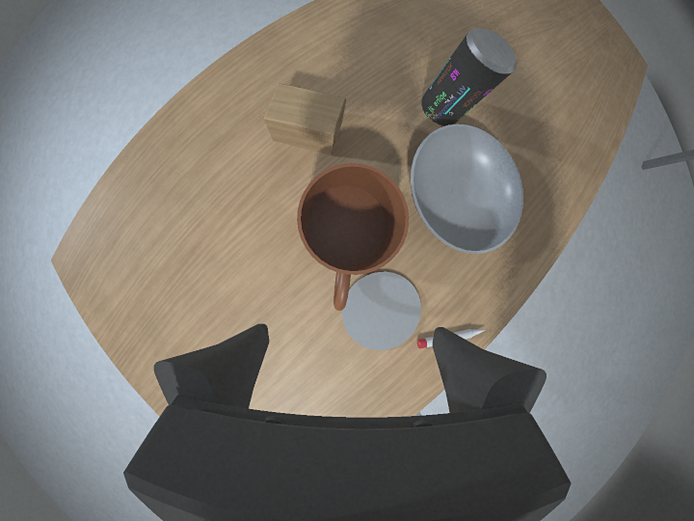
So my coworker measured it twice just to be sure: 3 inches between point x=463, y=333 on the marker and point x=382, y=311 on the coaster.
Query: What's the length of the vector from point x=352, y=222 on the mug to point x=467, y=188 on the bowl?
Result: 4.2 inches.
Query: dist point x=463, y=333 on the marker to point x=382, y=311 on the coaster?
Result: 3 inches.
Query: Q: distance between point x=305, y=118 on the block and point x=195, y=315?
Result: 7 inches.
